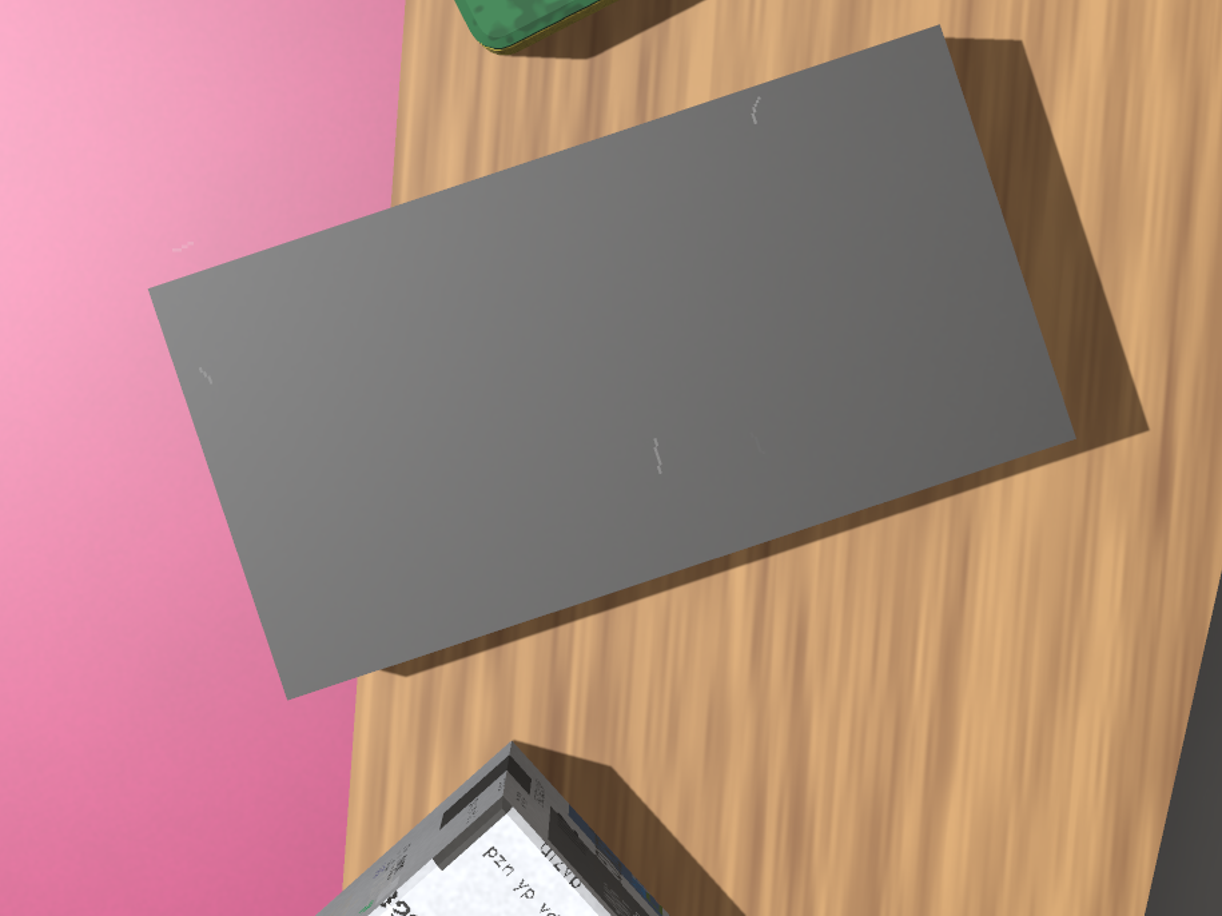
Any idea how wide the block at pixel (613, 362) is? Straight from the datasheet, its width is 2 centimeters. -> 2 centimeters, going by the figure you gave.
